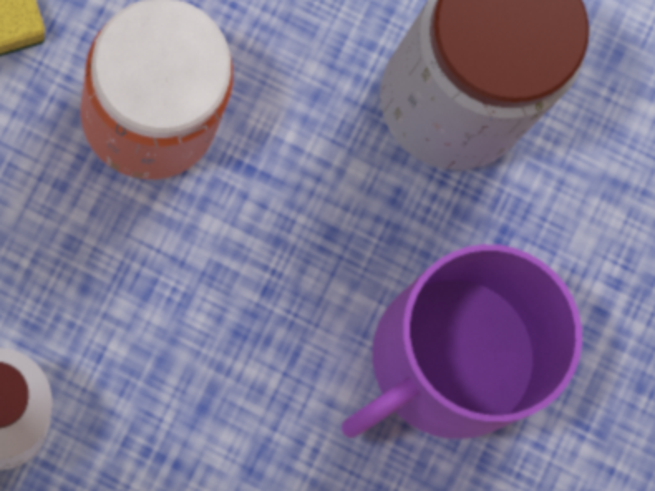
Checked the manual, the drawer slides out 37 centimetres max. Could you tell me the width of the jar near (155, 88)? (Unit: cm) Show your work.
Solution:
Depth ≈ 107.8 cm
Edge pixels: (86, 61), (220, 114)
Apparent size = √((220 − 86)² + (114 − 61)²) = 144 px
Focal length ≈ 2220 px
True size = depth × apparent size ÷ focal length = 107.8 × 144 ÷ 2220 = 7.0 cm
